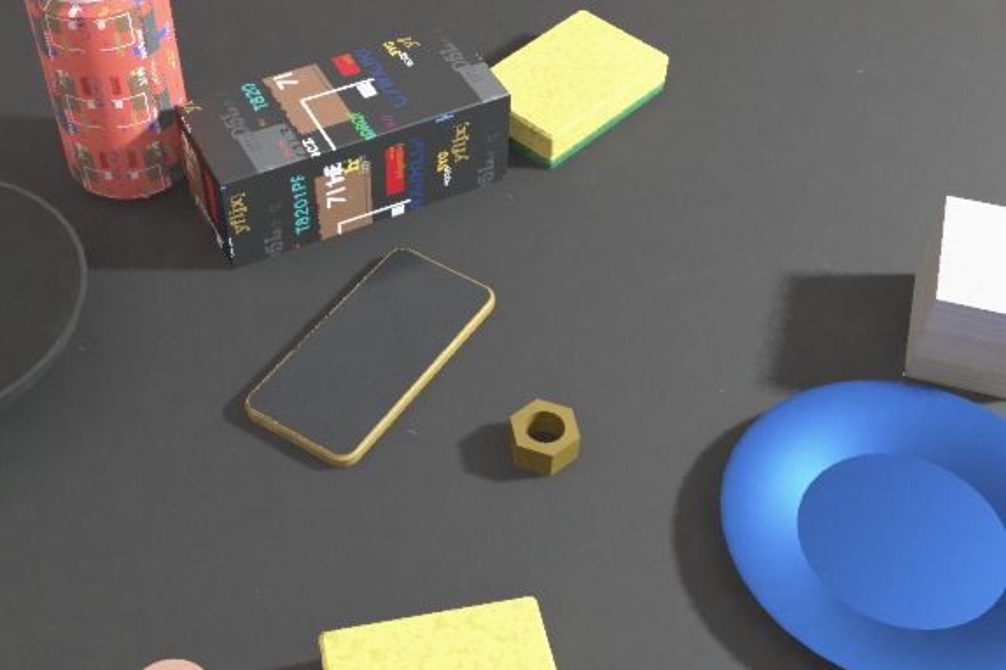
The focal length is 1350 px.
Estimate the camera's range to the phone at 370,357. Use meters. roughly 0.716 m
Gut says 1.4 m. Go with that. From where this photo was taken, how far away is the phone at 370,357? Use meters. roughly 0.716 m
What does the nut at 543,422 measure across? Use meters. roughly 0.036 m
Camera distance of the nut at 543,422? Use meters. roughly 0.691 m
